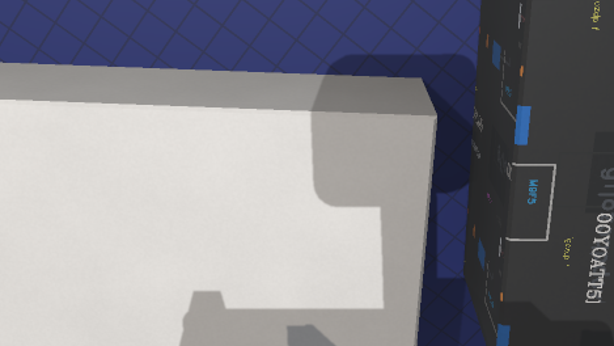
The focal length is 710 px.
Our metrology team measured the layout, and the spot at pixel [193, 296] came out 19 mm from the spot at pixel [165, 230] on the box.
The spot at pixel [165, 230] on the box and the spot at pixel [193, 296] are 19 mm apart.
